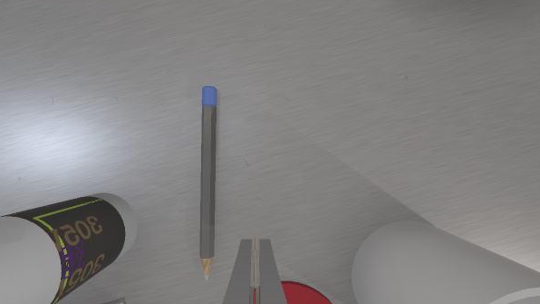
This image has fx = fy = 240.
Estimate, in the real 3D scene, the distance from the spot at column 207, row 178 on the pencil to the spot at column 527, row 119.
approx. 230 mm
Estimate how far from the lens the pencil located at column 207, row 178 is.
approx. 162 mm
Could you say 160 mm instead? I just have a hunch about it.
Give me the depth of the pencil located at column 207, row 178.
approx. 162 mm
